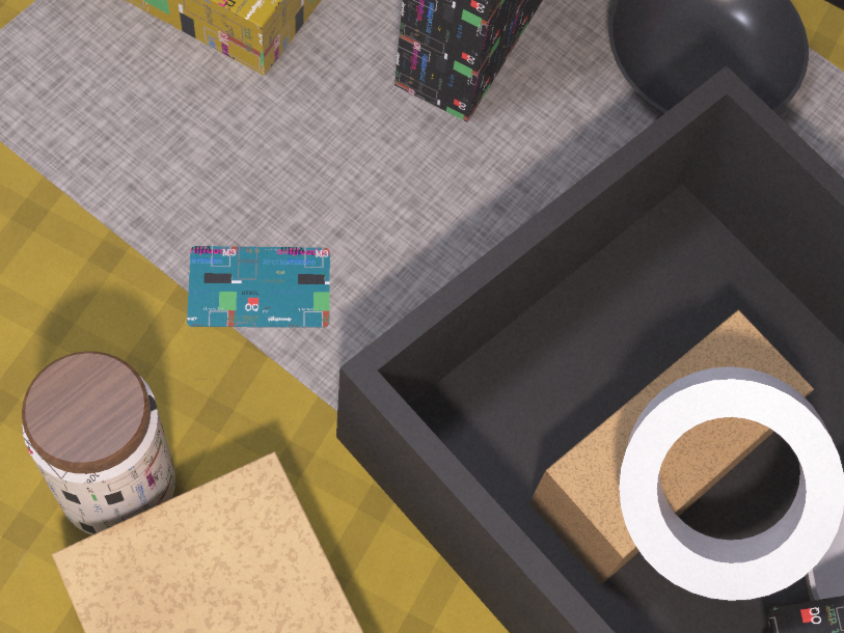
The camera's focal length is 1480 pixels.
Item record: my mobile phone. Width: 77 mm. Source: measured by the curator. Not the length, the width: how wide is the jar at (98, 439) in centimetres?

6.5 cm

